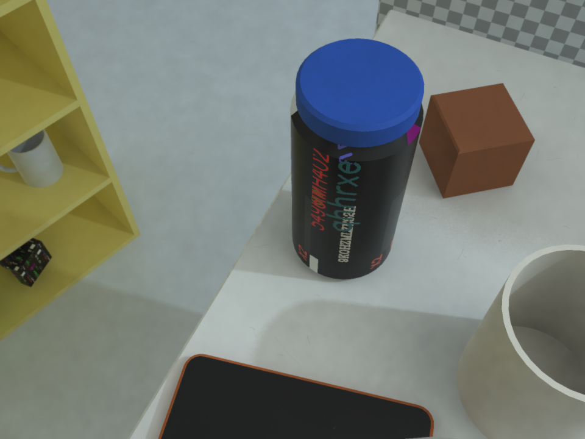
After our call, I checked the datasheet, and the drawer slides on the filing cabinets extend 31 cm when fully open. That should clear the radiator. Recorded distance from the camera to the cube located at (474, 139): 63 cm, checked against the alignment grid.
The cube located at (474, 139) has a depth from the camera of 63 cm.
